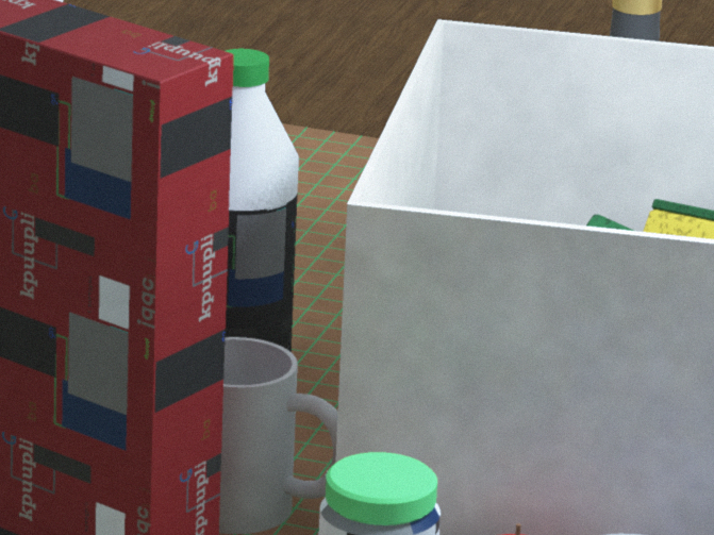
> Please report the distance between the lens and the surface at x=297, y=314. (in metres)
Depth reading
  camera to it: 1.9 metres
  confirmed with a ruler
1.9
